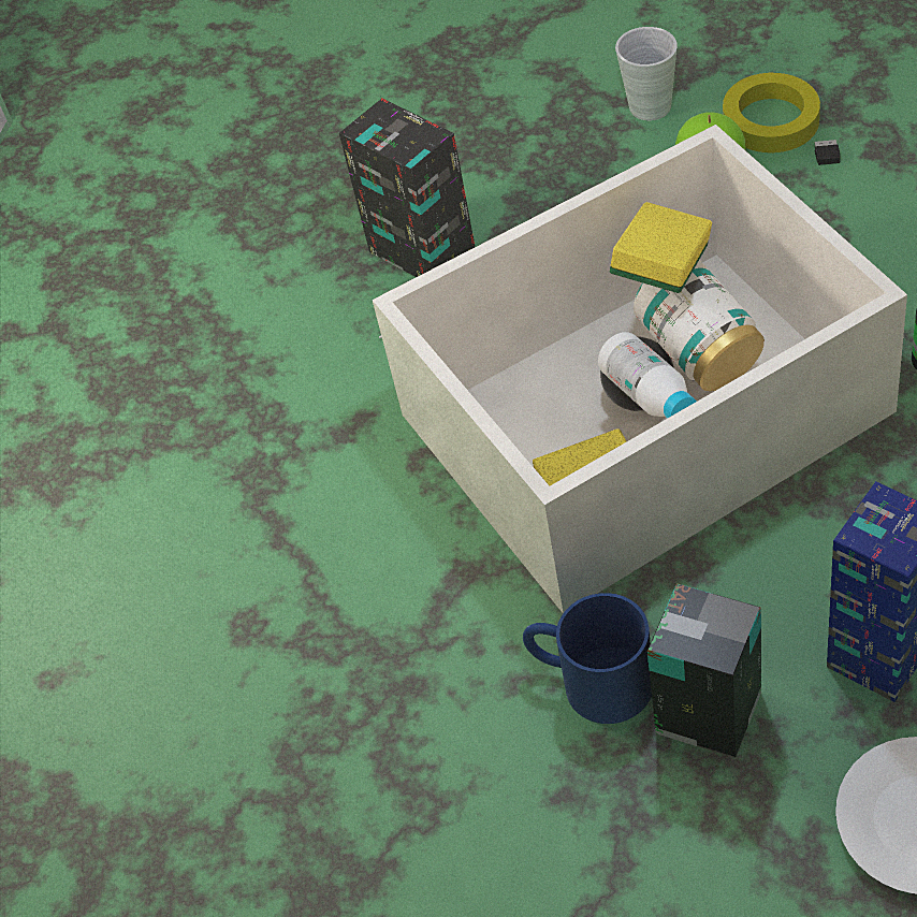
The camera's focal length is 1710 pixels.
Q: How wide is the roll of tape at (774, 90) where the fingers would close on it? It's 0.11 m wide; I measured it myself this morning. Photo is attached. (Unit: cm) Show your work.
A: Real size = 11.0 cm (as stated)
So the width is 11.0 cm.
